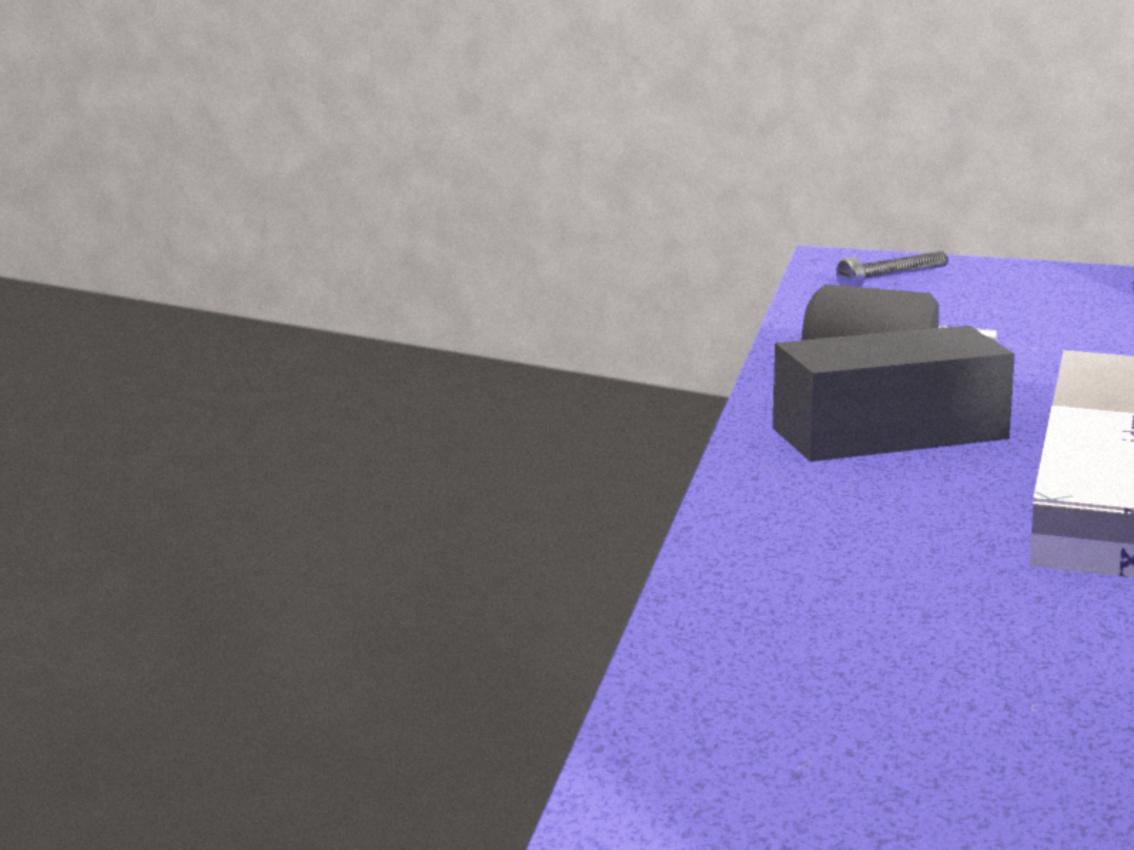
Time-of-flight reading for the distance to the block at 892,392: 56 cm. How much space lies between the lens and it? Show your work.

Depth = 56.0 cm (given)
So the depth is 56.0 cm.
